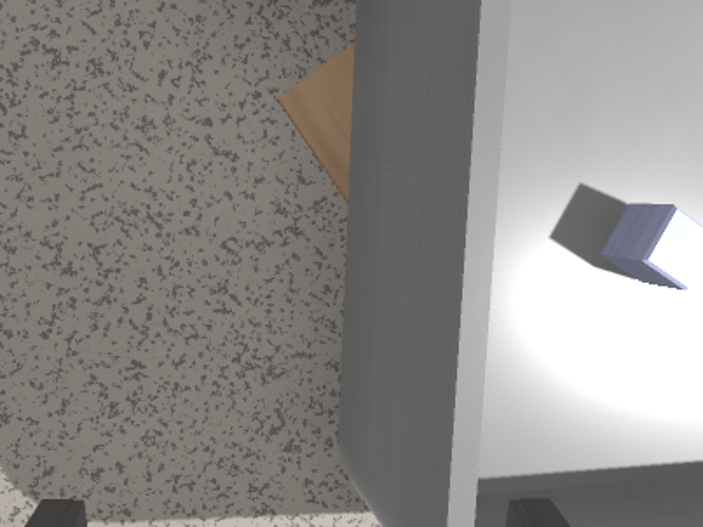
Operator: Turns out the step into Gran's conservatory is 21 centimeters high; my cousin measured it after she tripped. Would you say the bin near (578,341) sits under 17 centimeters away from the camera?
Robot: No.
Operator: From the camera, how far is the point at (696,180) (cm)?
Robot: 27
